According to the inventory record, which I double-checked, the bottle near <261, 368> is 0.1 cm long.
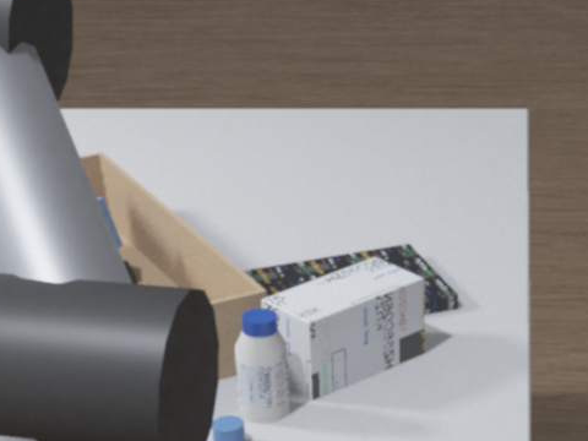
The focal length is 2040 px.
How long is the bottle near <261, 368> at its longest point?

Roughly 0.1 m. The 0.1 cm figure must have the wrong number or unit.

